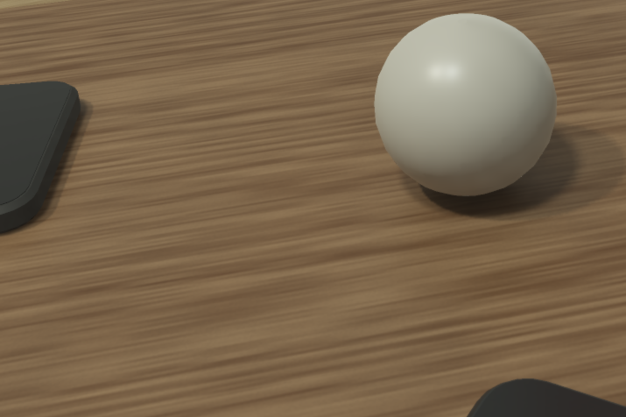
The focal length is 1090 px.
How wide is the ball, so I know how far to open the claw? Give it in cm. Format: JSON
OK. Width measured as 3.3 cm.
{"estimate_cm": 3.3}

